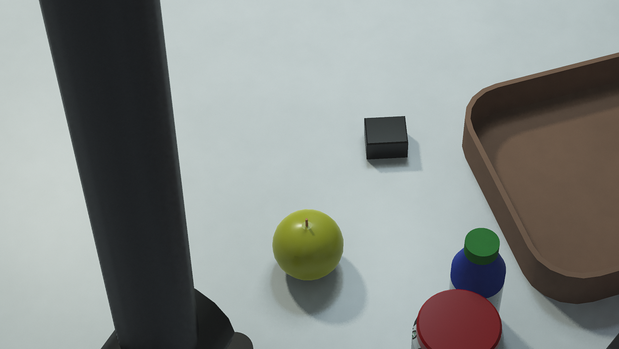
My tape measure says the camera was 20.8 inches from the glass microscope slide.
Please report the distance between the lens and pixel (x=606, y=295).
Around 45.1 inches
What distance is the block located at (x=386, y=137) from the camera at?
Around 49.1 inches
